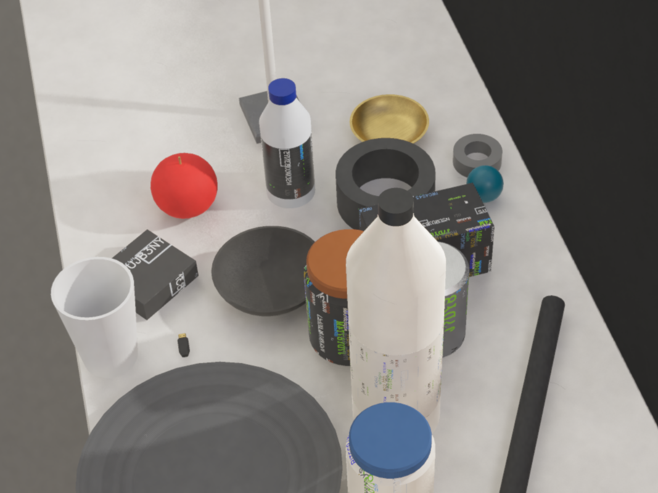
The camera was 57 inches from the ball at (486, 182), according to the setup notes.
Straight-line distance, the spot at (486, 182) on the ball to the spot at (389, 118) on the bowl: 7 inches.
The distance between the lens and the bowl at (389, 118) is 62 inches.
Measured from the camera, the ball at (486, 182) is 57 inches away.
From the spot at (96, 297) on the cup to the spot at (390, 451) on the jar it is 14 inches.
